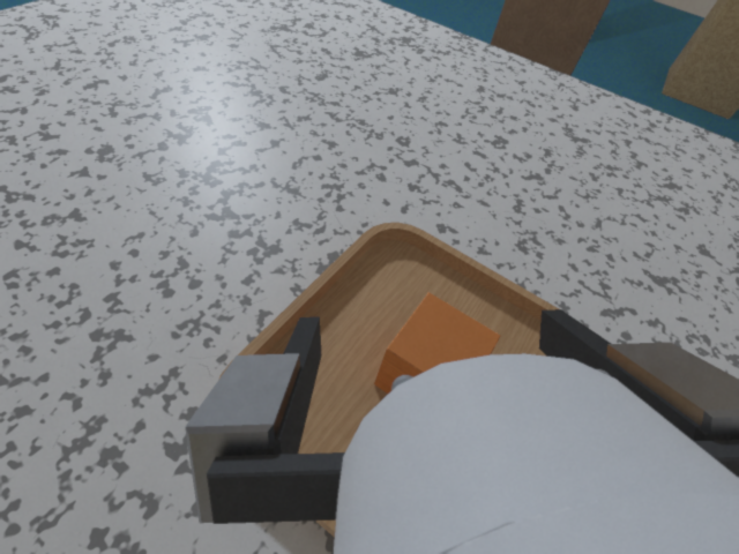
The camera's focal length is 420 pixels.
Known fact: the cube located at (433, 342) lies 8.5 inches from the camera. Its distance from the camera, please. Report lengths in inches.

8.5 inches

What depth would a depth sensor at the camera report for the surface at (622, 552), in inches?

1.1 inches

